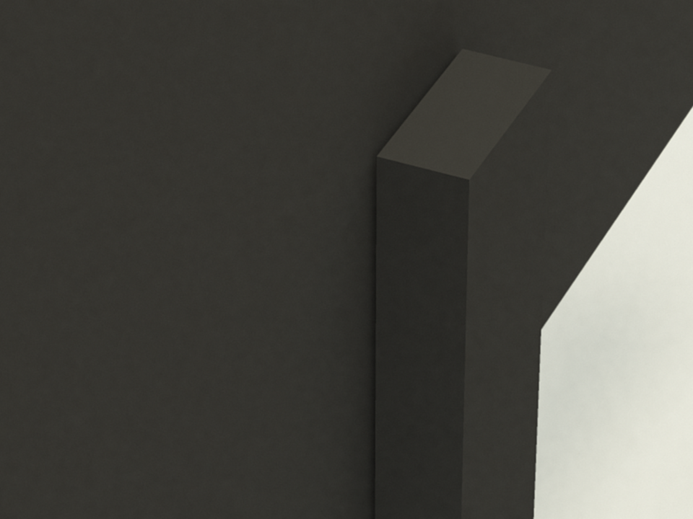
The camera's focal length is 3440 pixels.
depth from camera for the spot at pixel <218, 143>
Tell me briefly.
The range from the camera to the spot at pixel <218, 143> is 76.3 cm.
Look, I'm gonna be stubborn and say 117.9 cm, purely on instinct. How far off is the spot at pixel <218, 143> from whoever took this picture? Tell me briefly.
Relative to the camera, the spot at pixel <218, 143> sits at a depth of 76.3 cm.
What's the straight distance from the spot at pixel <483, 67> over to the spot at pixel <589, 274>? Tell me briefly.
Going straight from the spot at pixel <483, 67> to the spot at pixel <589, 274> covers 41 cm.
